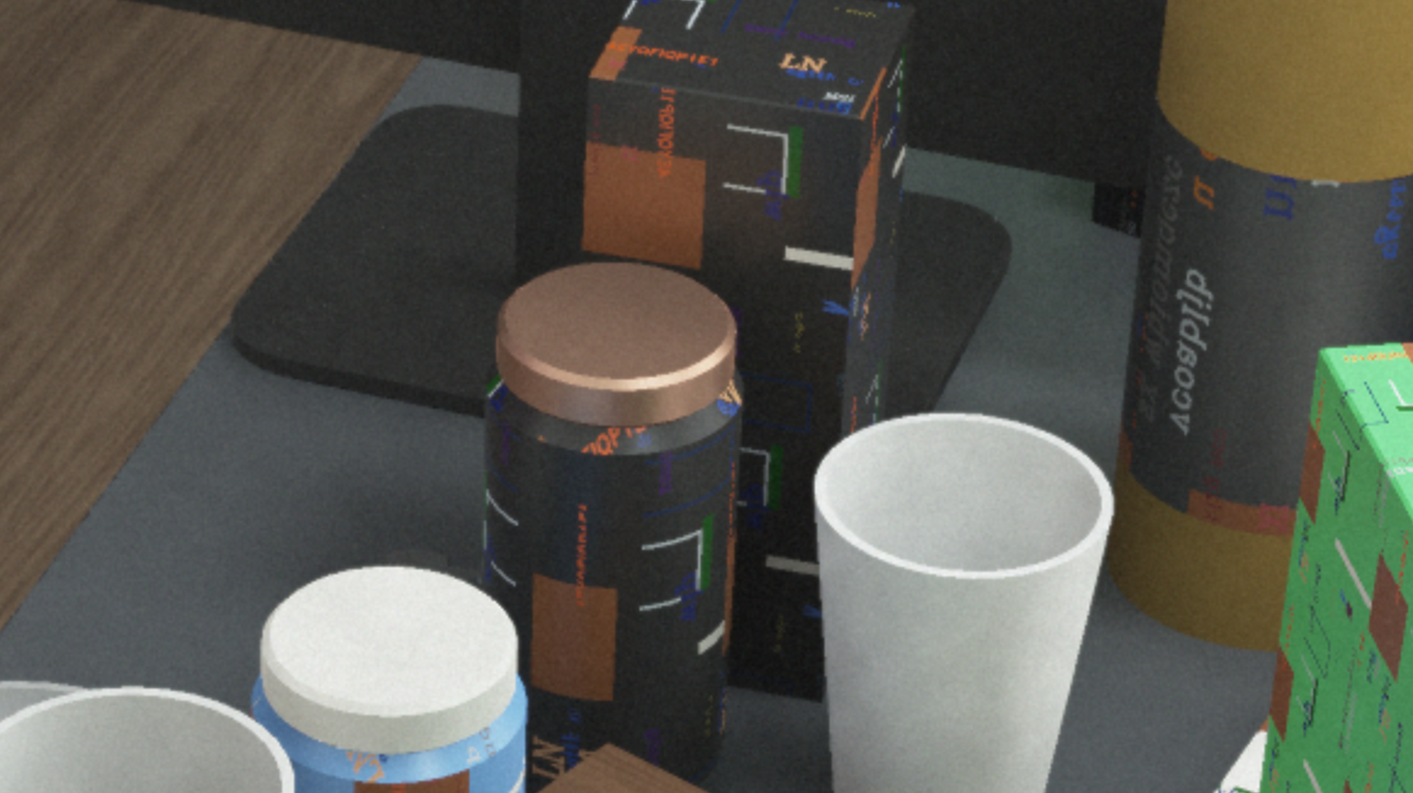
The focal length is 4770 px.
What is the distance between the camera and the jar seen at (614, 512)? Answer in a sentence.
In camera coordinates, the jar seen at (614, 512) has a depth of 1.24 meters.
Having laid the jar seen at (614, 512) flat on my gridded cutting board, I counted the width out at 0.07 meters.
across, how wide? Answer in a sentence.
The span of the jar seen at (614, 512) from edge to edge is 0.07 meters.
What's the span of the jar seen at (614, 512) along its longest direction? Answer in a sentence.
The longest visible dimension of the jar seen at (614, 512) is 0.14 meters.
